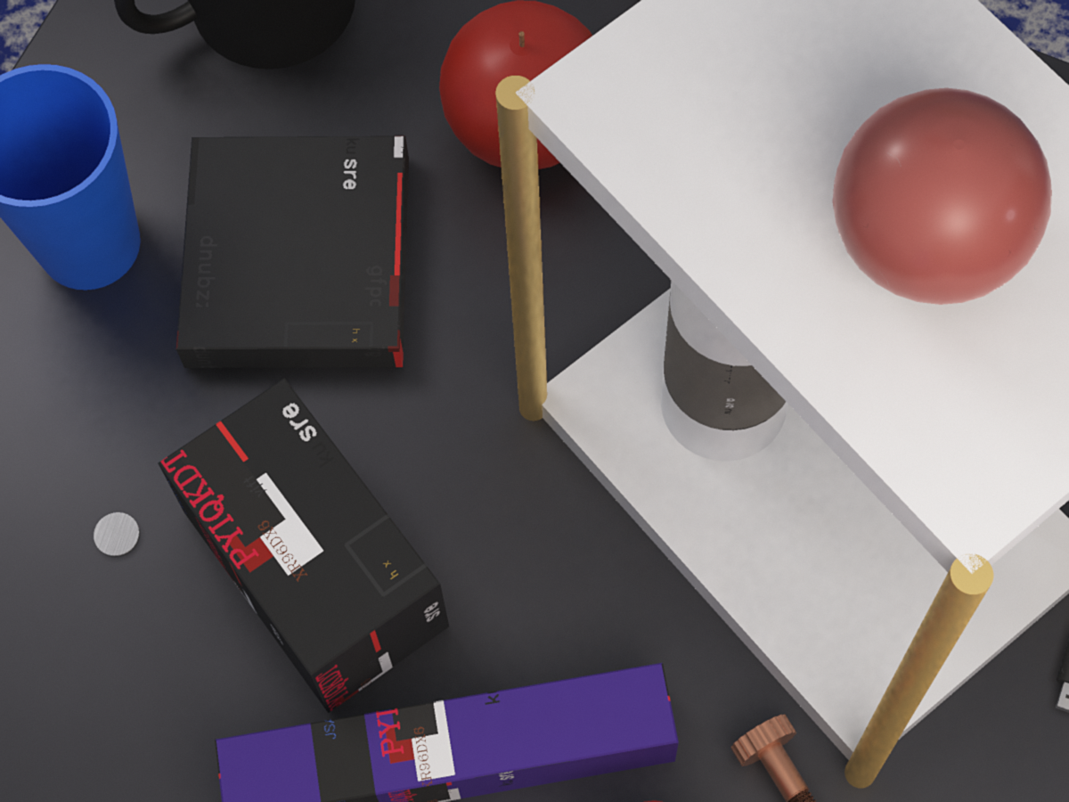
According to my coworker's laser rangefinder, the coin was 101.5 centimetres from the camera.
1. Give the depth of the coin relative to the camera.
101.5 centimetres
